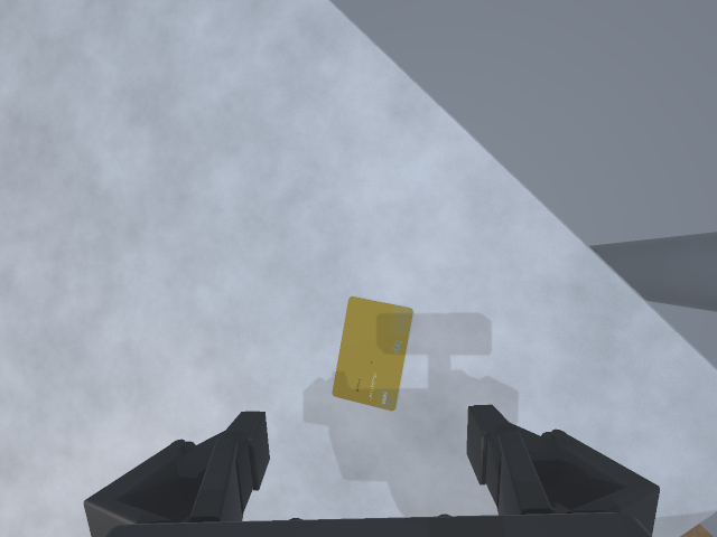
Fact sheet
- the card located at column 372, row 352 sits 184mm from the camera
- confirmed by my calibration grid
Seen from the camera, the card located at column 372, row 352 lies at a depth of 184mm.
